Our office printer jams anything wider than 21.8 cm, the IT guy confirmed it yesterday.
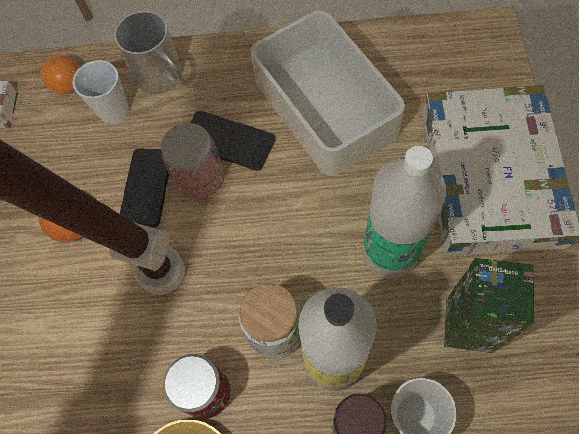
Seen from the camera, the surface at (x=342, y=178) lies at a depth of 100.4 cm.
